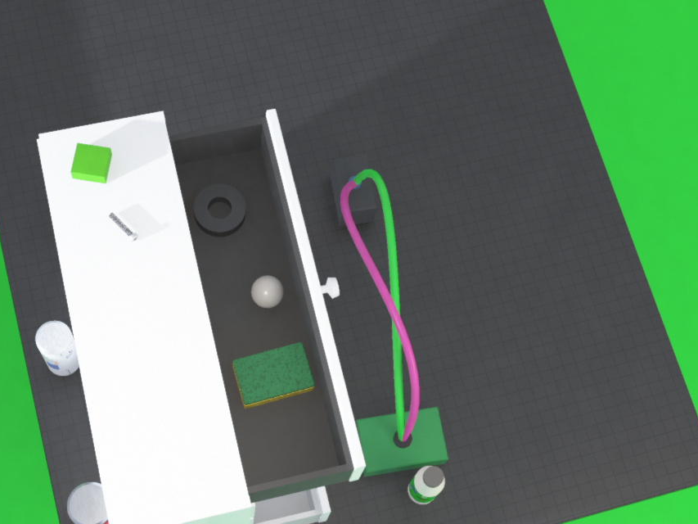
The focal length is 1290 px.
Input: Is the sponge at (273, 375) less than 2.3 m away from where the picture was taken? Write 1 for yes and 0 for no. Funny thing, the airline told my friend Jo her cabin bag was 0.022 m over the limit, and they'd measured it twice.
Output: 1
